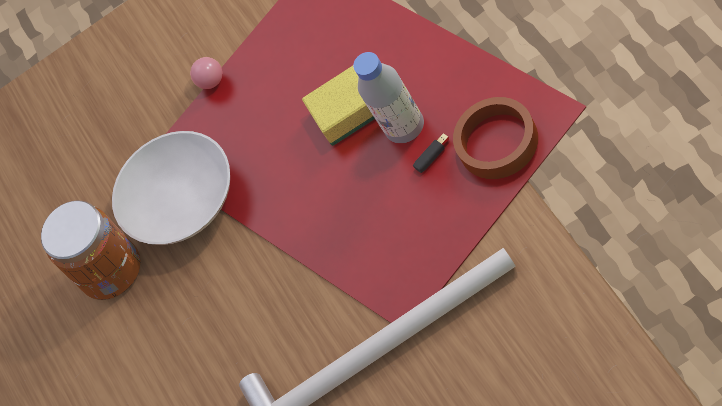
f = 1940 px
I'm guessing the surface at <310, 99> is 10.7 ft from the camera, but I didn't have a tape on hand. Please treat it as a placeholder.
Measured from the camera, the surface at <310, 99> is 7.6 ft away.
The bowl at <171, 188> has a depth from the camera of 7.8 ft.
